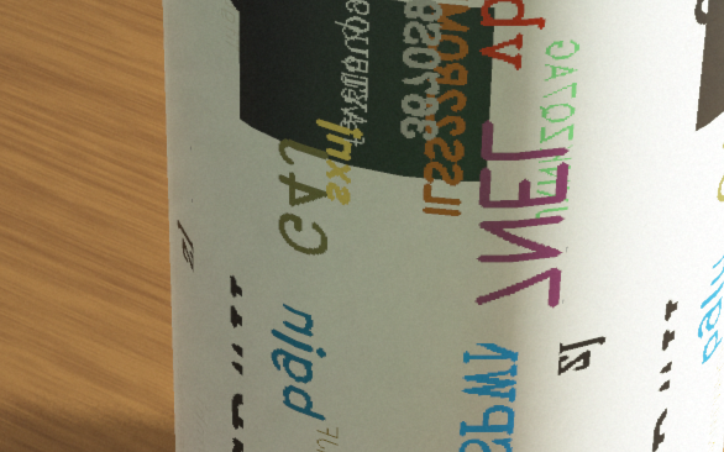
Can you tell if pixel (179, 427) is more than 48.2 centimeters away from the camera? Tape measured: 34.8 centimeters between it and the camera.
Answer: no
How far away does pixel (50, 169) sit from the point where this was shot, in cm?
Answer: 45.5
